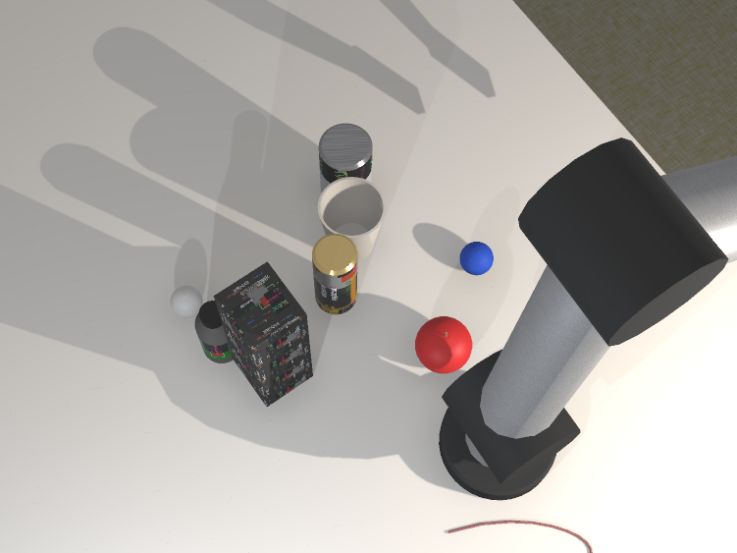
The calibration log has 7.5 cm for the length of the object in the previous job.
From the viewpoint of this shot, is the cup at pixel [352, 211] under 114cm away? no
